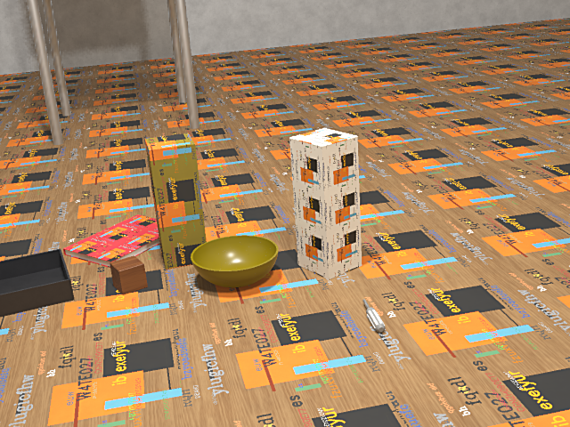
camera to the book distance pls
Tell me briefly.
Maybe 49.9 inches.
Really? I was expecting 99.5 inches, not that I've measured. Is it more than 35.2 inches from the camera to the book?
Yes.
